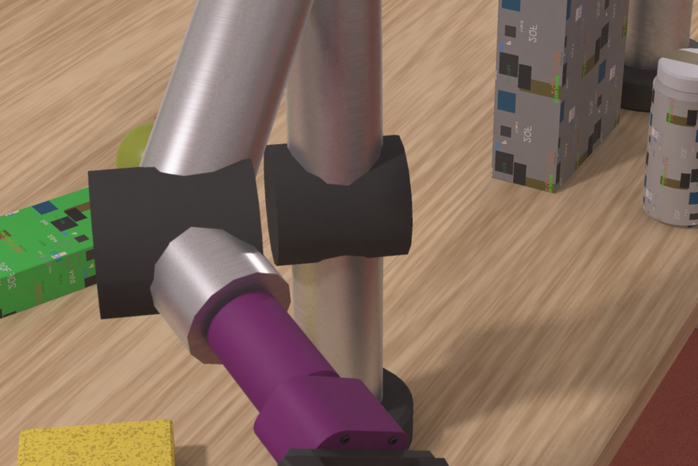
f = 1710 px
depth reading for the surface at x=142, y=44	182.4cm
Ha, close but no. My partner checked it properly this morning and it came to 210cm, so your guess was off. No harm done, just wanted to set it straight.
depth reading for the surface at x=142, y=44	210cm
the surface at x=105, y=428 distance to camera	137.1cm
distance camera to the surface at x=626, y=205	175.2cm
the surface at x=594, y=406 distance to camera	146cm
